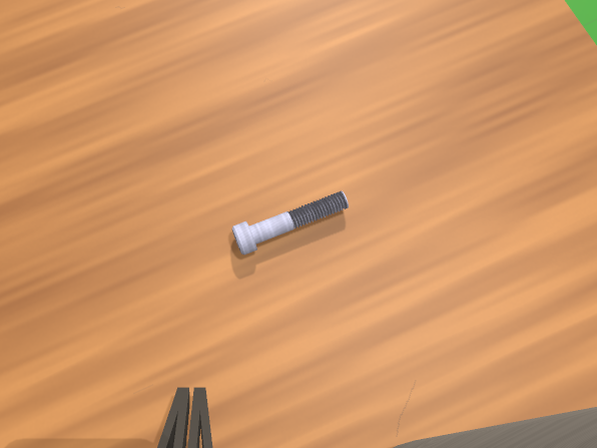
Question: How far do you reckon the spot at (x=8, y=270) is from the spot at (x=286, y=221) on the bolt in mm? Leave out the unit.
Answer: 72

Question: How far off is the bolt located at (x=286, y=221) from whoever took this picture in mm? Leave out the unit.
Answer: 148

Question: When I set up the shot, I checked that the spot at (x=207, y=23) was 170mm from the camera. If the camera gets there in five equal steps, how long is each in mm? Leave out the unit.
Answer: 34

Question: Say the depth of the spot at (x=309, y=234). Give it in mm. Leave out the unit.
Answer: 153

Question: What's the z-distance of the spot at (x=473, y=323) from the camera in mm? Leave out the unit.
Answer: 149

